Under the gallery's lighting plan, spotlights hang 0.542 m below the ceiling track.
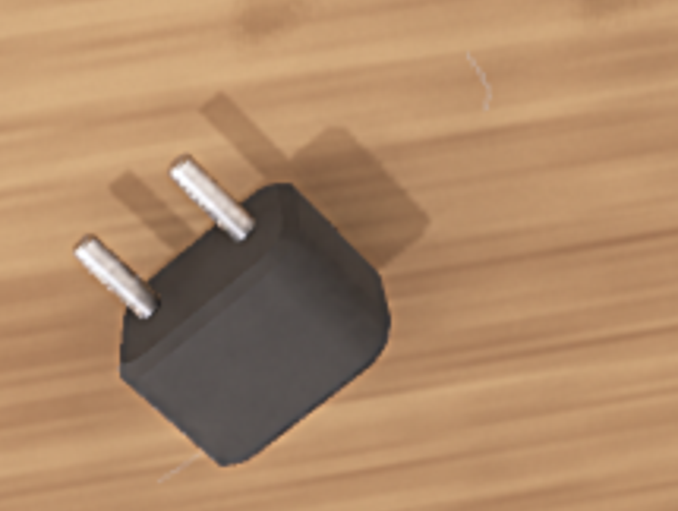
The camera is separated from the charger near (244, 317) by 0.191 m.
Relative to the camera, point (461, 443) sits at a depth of 0.236 m.
